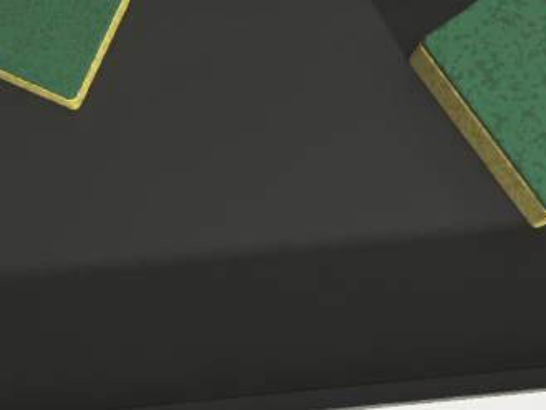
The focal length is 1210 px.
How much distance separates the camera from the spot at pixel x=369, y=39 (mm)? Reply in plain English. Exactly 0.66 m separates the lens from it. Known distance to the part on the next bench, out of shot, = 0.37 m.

The z-distance from the camera to the spot at pixel x=369, y=39 is 660 millimetres.

